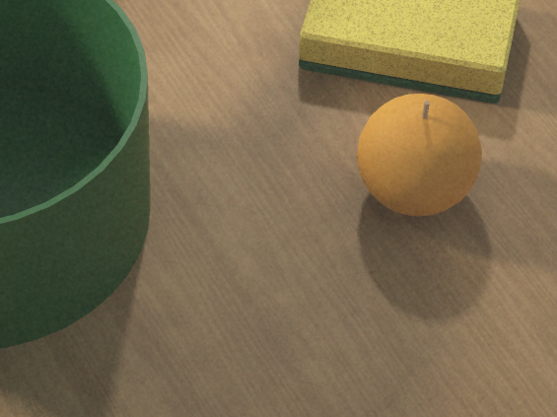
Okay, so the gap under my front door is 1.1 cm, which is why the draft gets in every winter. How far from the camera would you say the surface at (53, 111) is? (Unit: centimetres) The surface at (53, 111) sits about 80.9 cm away.
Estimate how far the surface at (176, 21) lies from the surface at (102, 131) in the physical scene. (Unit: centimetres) Close to 9.1 cm.
